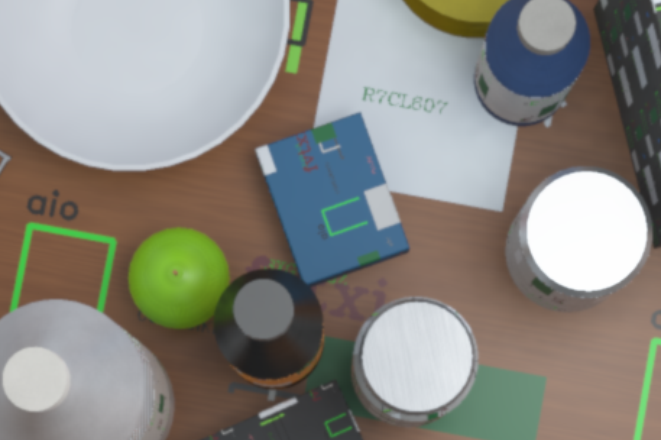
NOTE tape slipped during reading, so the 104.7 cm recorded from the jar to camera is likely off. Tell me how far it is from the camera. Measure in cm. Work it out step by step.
True size ≈ 7.0 cm
Edges: (352, 361), (478, 361)
Size in the image = 478 − 352 = 126 px
Focal length ≈ 2260 px
Depth = focal length × true size ÷ size in the image = 2260 × 7.0 ÷ 126 = 125.6 cm
